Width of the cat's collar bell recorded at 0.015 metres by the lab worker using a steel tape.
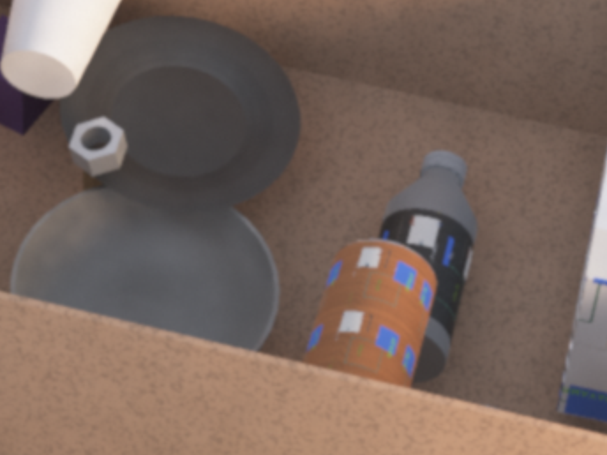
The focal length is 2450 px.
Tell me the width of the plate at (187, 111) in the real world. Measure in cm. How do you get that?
Depth ≈ 164.9 cm
Edges: (93, 55), (276, 178)
Apparent span = sqrt((276 - 93)^2 + (178 - 55)^2) = 220 px
True span = depth * apparent span / focal length = 164.9 * 220 / 2450 = 14.8 cm
